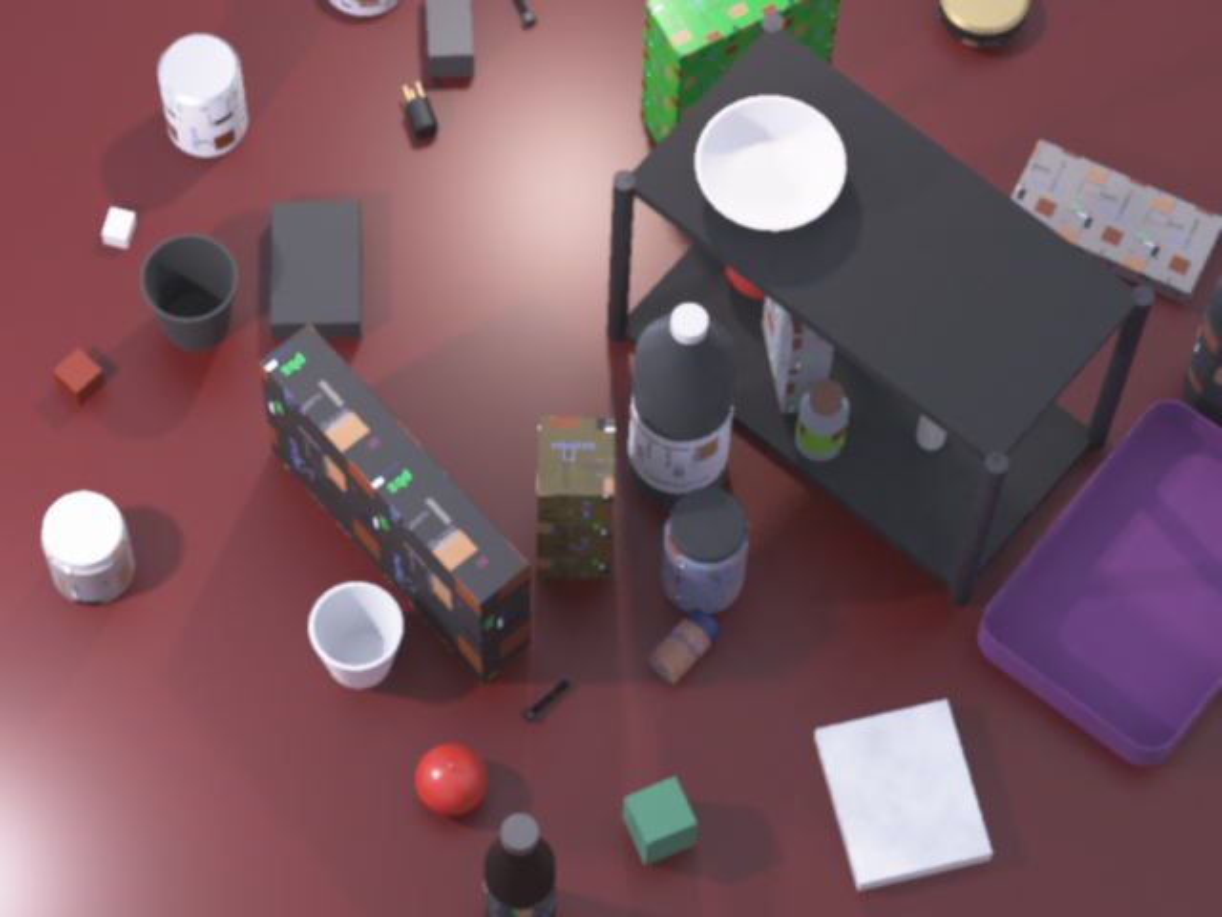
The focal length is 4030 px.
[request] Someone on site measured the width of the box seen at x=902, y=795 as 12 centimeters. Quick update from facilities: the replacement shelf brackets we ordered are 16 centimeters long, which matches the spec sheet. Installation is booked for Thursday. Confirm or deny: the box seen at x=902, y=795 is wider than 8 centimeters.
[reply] yes
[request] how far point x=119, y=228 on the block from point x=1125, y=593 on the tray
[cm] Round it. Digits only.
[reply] 97
